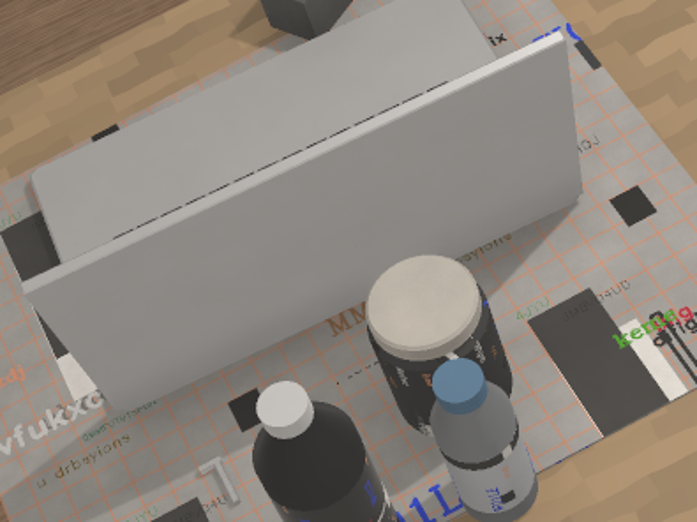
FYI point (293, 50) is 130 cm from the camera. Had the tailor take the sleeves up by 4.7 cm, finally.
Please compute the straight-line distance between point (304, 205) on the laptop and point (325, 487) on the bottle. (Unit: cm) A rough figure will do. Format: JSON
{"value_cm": 15}
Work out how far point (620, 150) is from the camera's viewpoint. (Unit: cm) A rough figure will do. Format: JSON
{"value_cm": 120}
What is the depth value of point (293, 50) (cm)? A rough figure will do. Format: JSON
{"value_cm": 130}
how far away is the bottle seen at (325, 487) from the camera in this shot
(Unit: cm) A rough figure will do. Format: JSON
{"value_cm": 100}
